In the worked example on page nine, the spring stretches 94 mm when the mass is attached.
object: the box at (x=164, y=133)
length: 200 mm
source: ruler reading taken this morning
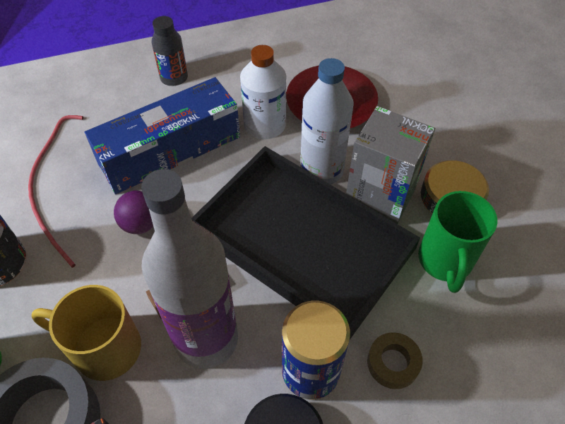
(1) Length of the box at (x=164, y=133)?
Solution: 200 mm
